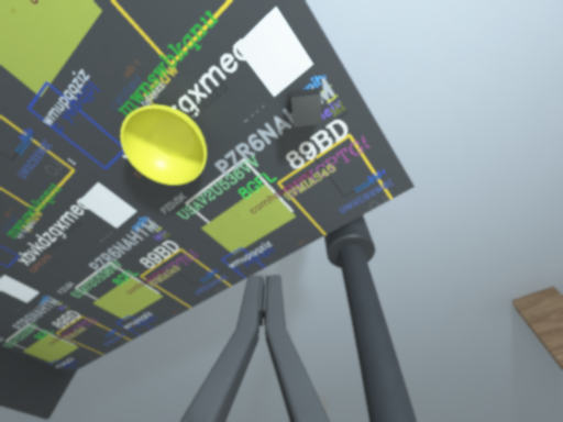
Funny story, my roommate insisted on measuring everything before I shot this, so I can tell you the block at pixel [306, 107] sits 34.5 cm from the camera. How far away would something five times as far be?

172.5 cm

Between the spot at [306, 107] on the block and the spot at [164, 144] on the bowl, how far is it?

21.8 cm

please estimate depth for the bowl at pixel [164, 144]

41.2 cm

